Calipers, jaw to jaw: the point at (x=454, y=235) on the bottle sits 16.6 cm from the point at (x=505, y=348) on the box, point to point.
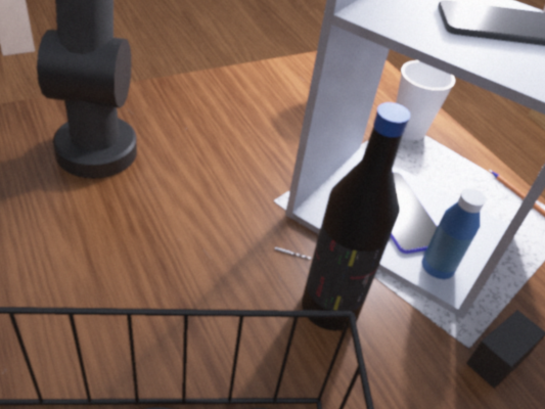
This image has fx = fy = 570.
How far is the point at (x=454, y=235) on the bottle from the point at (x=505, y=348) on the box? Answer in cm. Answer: 16.6 cm
